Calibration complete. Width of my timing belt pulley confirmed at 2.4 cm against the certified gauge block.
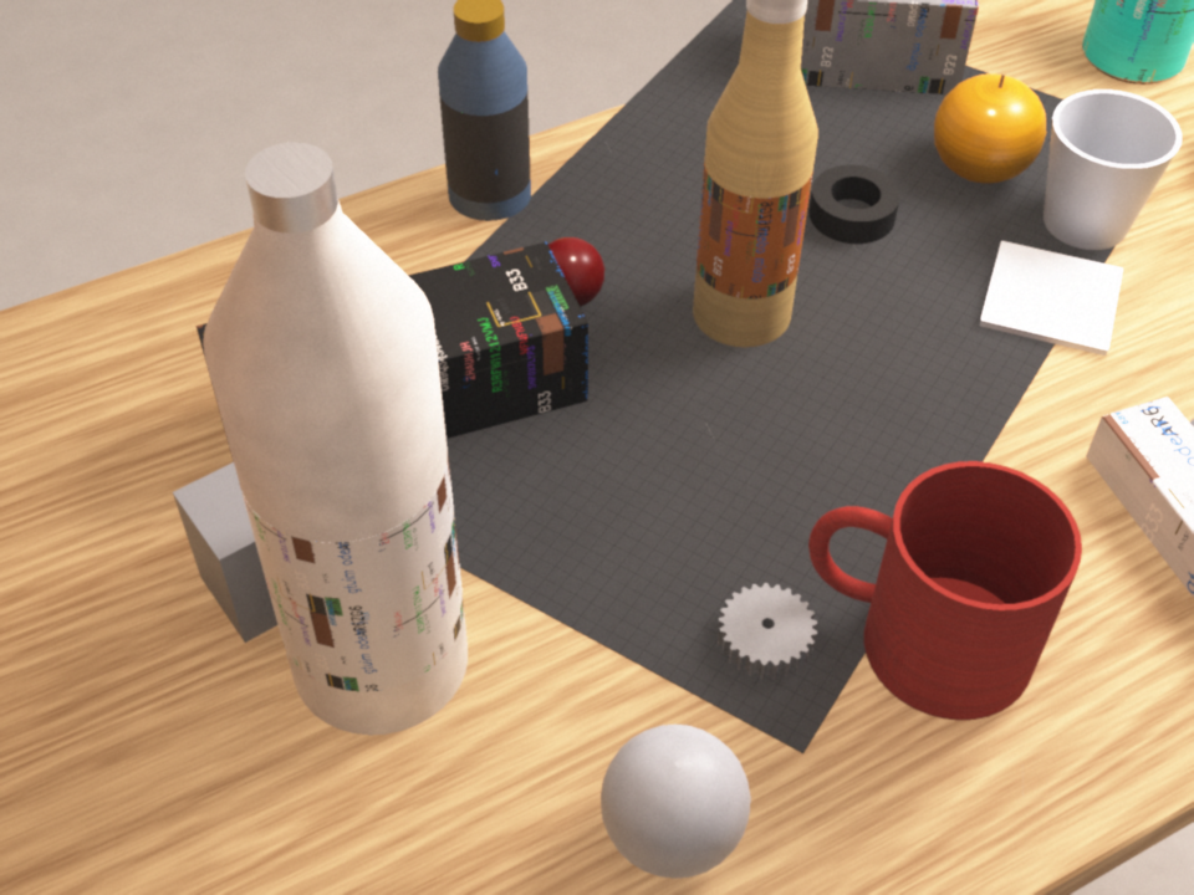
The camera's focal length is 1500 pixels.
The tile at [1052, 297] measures 7.5 cm across.
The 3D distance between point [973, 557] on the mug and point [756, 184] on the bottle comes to 22.7 cm.
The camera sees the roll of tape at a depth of 94.5 cm.
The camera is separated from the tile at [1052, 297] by 92 cm.
